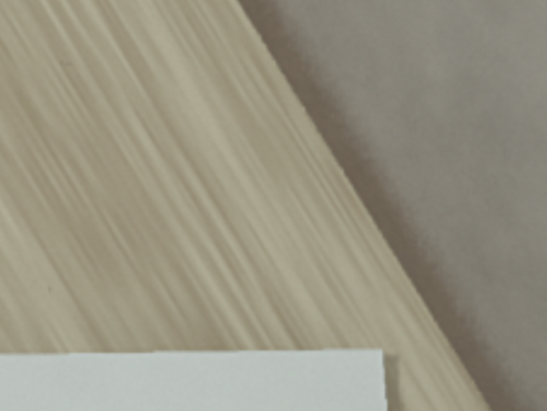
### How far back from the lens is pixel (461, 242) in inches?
20.5 in

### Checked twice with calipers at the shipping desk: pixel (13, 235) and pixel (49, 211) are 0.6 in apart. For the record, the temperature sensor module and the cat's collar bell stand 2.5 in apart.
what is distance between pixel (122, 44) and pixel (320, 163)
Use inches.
3.5 in

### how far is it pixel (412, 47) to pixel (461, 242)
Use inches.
5.2 in

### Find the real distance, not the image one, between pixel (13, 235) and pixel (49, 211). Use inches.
0.6 in

